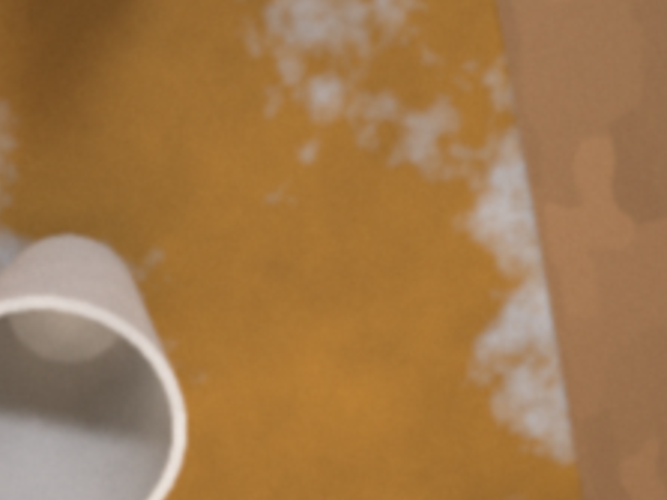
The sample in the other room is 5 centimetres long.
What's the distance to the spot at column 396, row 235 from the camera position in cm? 33.6 cm.
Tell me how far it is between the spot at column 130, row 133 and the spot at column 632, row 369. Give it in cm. 96.5 cm.
